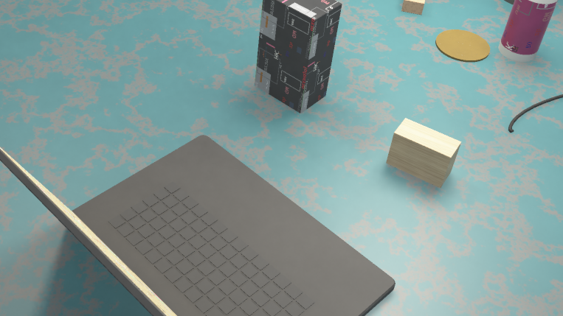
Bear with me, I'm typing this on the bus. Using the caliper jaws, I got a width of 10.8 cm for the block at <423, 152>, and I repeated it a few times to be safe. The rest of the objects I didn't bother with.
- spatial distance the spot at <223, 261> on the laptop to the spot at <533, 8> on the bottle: 84.2 cm
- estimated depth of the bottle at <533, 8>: 149.9 cm
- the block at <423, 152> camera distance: 127.5 cm
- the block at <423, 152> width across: 10.8 cm
